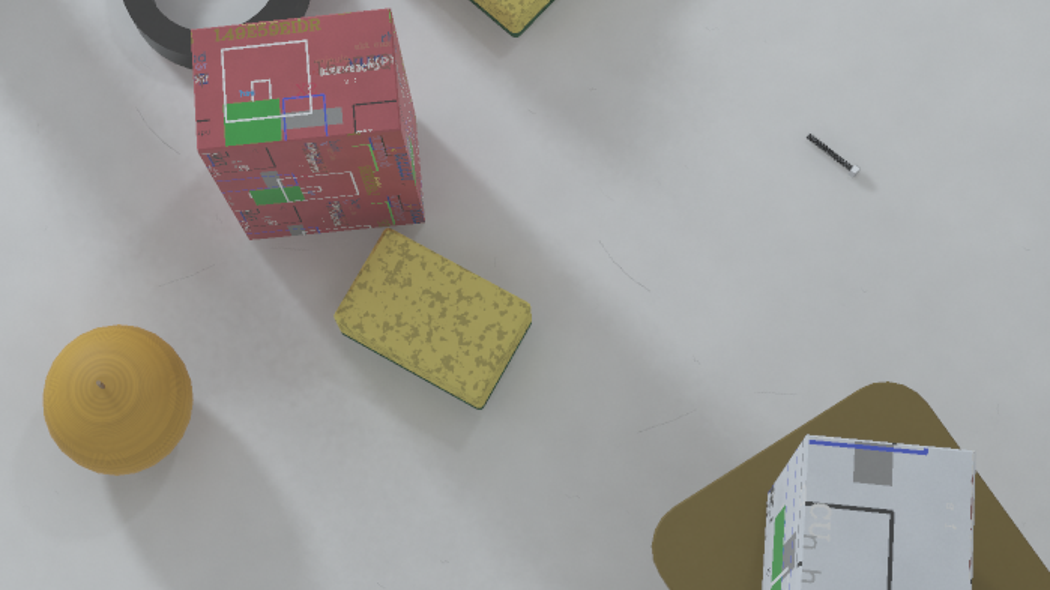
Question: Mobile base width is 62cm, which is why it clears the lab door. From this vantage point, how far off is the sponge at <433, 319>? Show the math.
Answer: Actual size ≈ 8.9 cm
Edges: (357, 275), (509, 360)
Size in pixels = sqrt((509 - 357)^2 + (360 - 275)^2) = 174 px
Focal length ≈ 2040 px
Distance from the camera = focal length * actual size / size in pixels = 2040 * 8.9 / 174 = 104.3 cm
